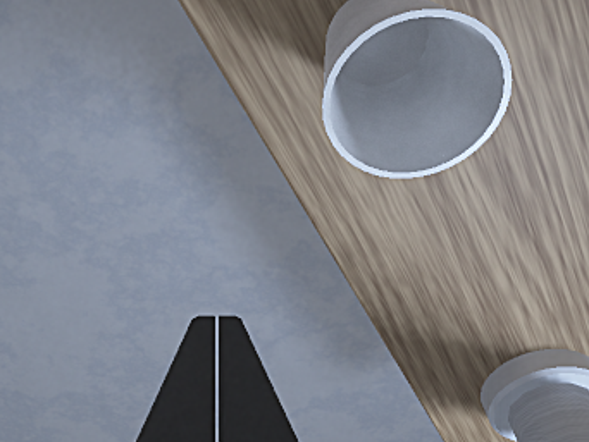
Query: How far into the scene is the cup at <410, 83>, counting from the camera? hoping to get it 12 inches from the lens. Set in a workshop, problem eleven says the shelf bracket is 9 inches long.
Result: Roughly 13.2 inches.
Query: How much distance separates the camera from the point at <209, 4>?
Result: I'd estimate 12.2 inches.
